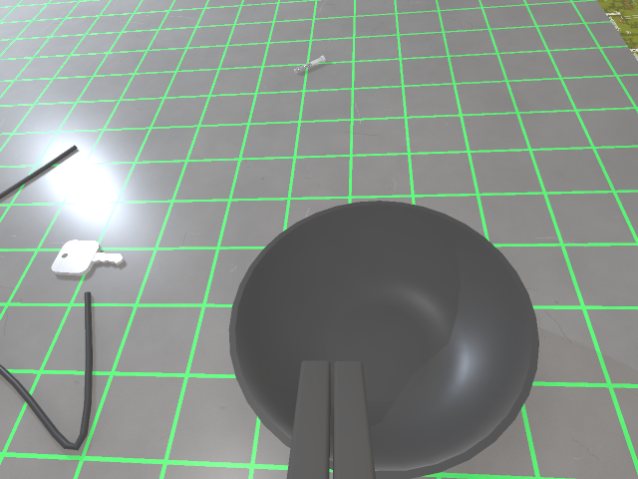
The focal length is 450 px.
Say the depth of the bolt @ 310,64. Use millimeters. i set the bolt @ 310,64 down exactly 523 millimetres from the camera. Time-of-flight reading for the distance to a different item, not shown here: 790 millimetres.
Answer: 523 millimetres, going by the figure you gave.
